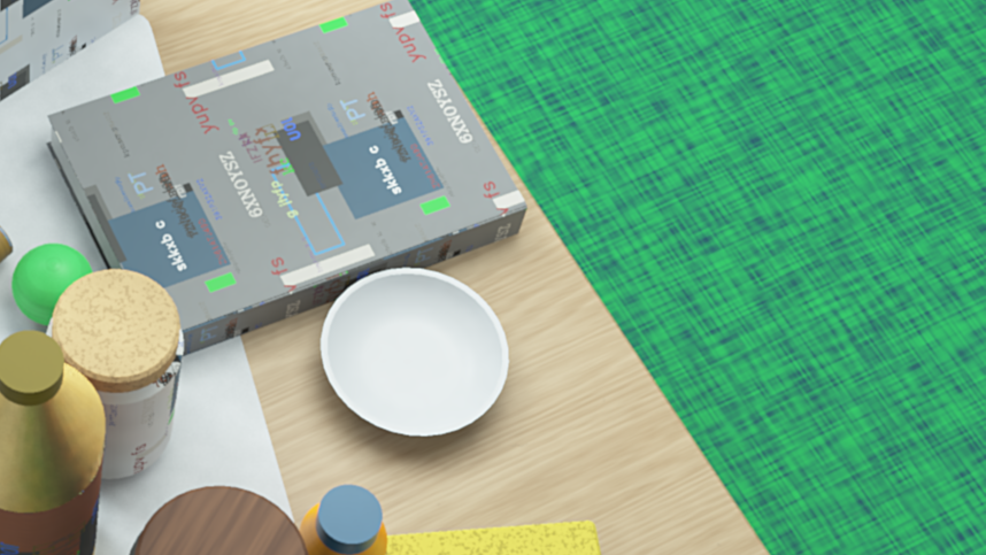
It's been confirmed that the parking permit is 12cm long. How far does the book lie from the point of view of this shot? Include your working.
Physical span ≈ 21.7 cm
Edge pixels: (95, 243), (469, 106)
Span in the image = √((469 - 95)² + (243 - 106)²) = 398 px
Focal length ≈ 2540 px
Distance from the camera = focal length × physical span / span in the image = 2540 × 21.7 / 398 = 138.5 cm
